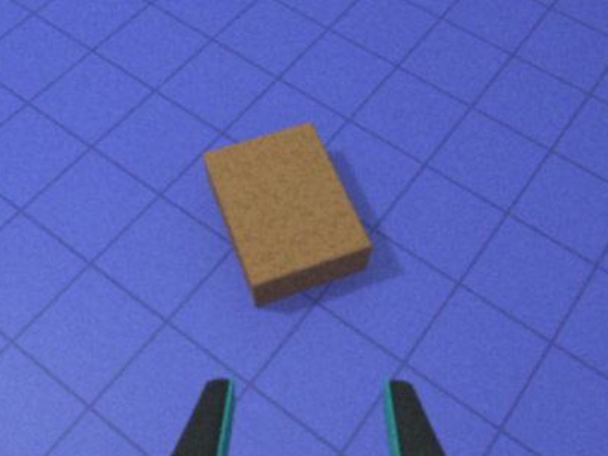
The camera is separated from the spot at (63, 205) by 28.7 cm.
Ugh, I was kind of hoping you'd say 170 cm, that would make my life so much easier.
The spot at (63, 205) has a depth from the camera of 28.7 cm.
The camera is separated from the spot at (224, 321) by 26.1 cm.
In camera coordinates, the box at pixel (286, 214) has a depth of 25.9 cm.
